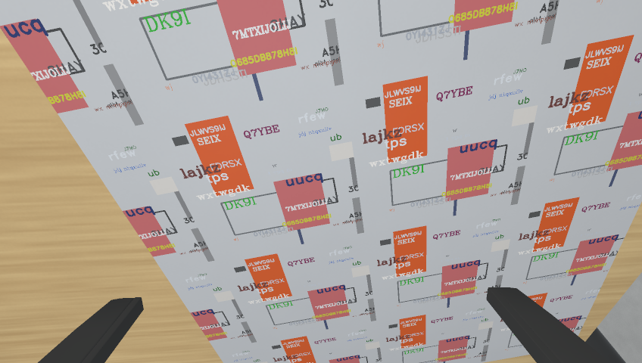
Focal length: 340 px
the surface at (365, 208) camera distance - 137 mm
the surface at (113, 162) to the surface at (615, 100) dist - 175 mm
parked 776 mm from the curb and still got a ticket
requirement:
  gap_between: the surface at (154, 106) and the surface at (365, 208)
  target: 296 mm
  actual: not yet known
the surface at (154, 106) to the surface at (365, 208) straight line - 84 mm
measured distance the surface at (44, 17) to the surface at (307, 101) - 74 mm
